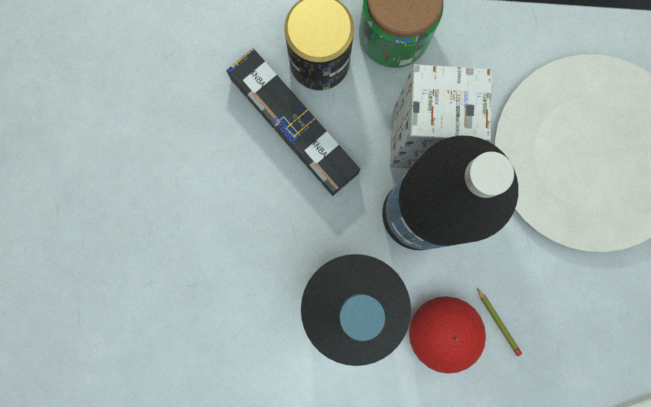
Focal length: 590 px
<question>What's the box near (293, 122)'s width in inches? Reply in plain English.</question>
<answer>The width across the box near (293, 122) works out to 1.7 in.</answer>
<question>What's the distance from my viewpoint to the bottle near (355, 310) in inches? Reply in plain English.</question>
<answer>The bottle near (355, 310) has a depth from the camera of 15.6 in.</answer>
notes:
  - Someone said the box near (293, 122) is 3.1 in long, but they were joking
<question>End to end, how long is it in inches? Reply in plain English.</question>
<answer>The span of the box near (293, 122) along its longest direction is 7.5 in.</answer>
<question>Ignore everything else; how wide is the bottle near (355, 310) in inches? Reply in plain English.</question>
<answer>The width across the bottle near (355, 310) works out to 3.4 in.</answer>
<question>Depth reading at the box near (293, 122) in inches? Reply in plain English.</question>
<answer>The depth of the box near (293, 122) is 27.1 in.</answer>
